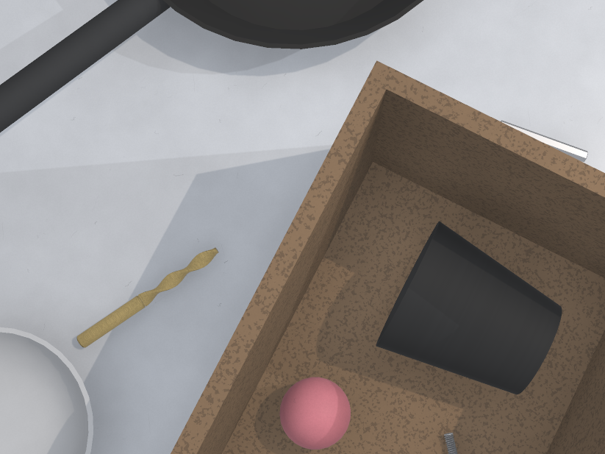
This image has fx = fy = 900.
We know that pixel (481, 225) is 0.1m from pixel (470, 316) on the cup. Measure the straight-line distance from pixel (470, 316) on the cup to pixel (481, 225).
0.1m
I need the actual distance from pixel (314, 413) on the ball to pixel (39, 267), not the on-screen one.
0.206m
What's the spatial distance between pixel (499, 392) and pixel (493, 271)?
0.098m
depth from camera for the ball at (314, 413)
0.525m
